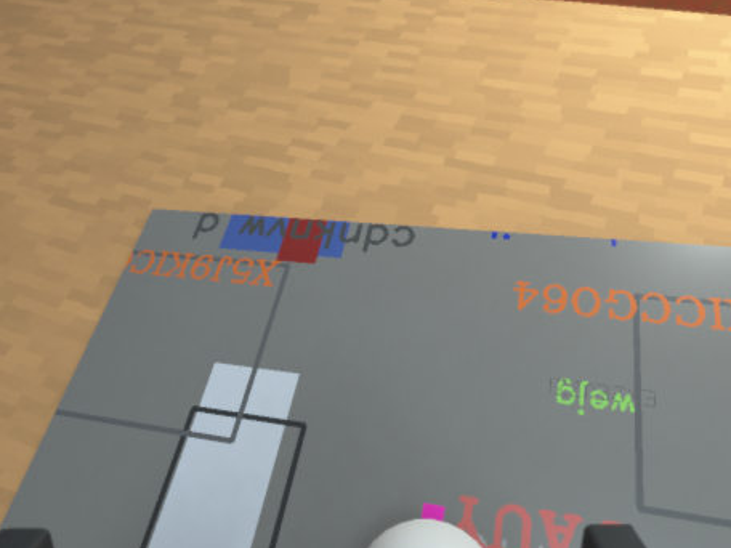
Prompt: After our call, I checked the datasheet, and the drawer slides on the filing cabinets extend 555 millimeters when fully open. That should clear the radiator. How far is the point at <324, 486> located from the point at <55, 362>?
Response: ~211 millimeters

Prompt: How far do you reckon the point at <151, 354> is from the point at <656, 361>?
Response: ~311 millimeters

